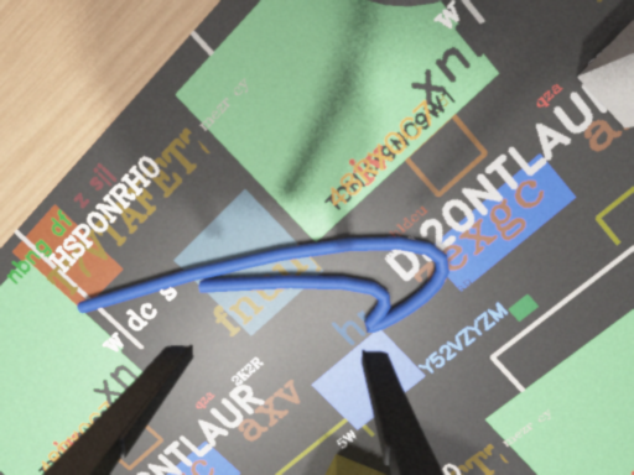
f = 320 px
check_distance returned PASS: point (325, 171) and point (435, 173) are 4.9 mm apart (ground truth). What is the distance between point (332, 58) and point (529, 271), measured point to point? Just about 13.1 cm.
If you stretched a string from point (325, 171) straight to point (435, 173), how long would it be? Roughly 4.9 cm. The 4.9 mm figure must have the wrong number or unit.
